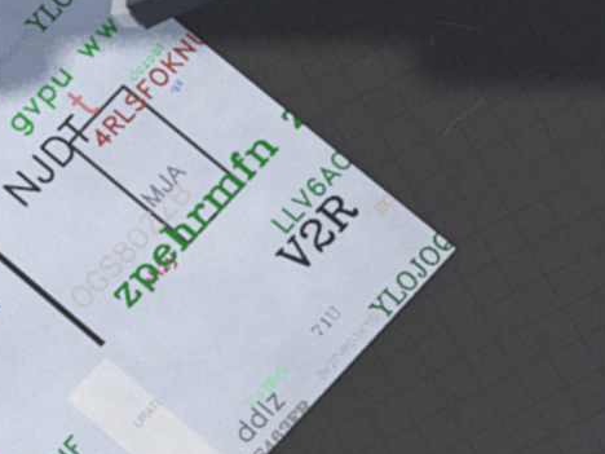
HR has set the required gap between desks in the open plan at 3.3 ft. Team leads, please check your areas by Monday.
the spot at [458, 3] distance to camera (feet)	4.5
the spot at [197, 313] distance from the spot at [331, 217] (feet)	0.2
